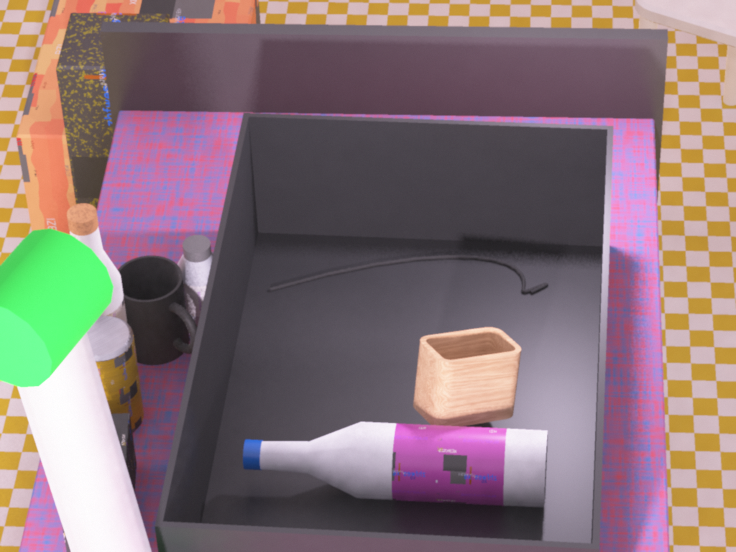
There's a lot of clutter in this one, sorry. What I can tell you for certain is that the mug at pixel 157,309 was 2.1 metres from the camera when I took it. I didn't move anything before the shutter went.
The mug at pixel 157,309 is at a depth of 2.1 metres.
